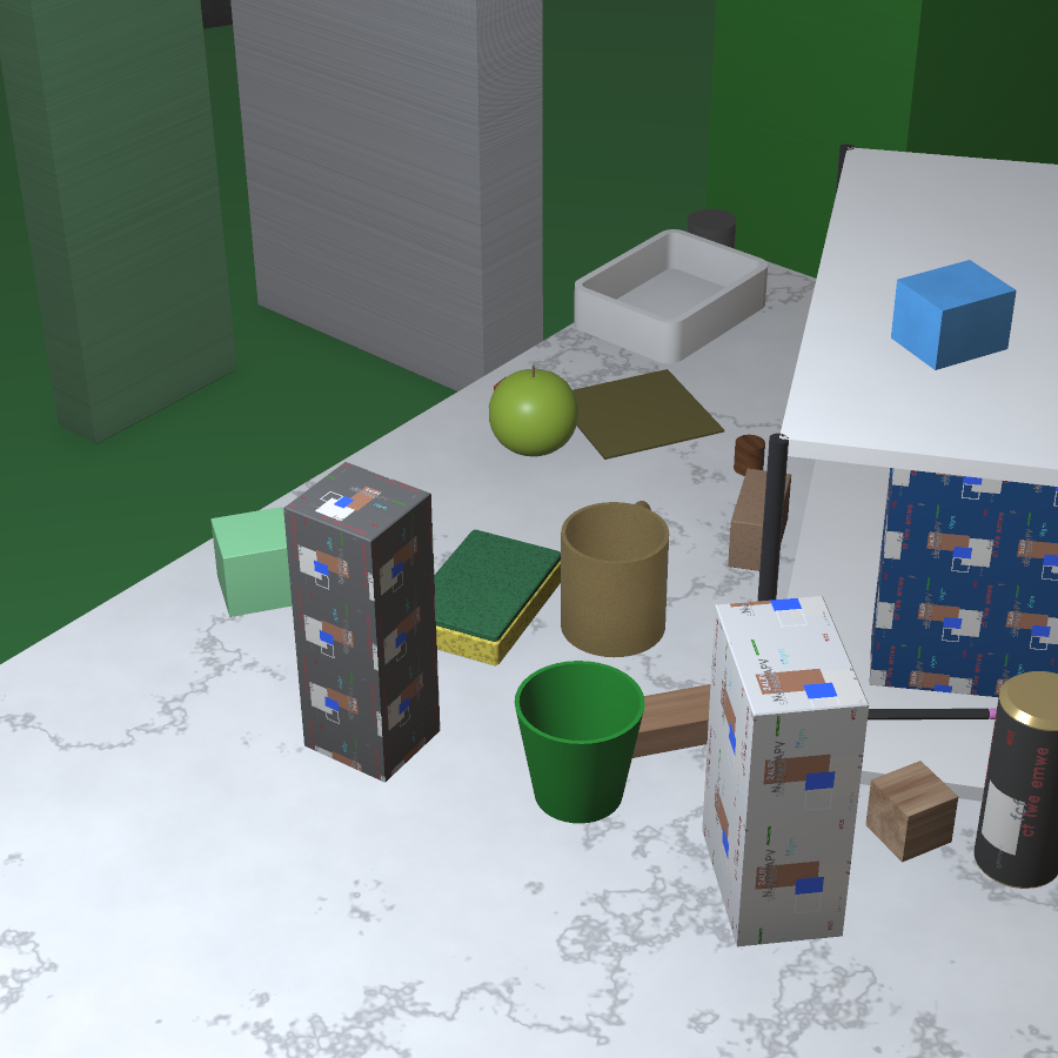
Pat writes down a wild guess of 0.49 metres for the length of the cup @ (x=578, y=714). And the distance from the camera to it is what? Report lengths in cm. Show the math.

Physical span ≈ 10.1 cm
Opposite edges: (551, 816), (589, 662)
Apparent span = √((589 − 551)² + (816 − 662)²) = 159 px
Focal length ≈ 2050 px
Depth = focal length × physical span ÷ apparent span = 2050 × 10.1 ÷ 159 = 130.2 cm
